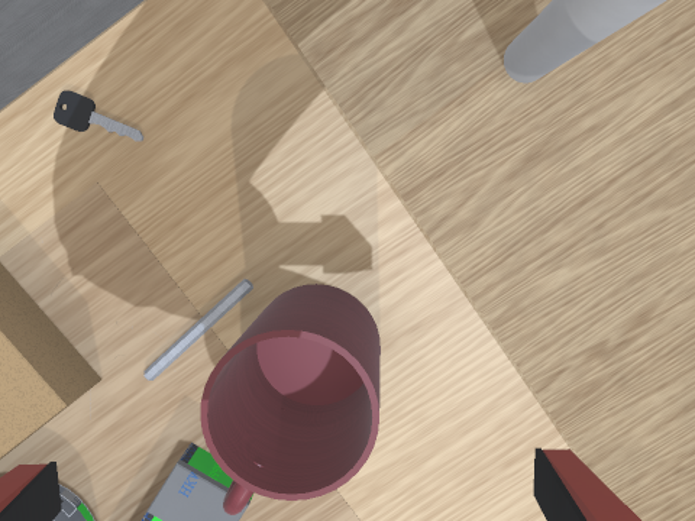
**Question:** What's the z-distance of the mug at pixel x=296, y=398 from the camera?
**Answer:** Seen from the camera, the mug at pixel x=296, y=398 lies at a depth of 36 centimeters.

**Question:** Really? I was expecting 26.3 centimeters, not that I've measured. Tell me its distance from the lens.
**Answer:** In camera coordinates, the mug at pixel x=296, y=398 has a depth of 36 centimeters.

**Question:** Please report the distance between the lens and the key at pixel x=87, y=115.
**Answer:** The camera depth at the key at pixel x=87, y=115 is 34.5 centimeters.

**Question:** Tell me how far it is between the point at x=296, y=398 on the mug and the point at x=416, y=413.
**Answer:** Straight-line distance, the point at x=296, y=398 on the mug to the point at x=416, y=413: 7.3 centimeters.

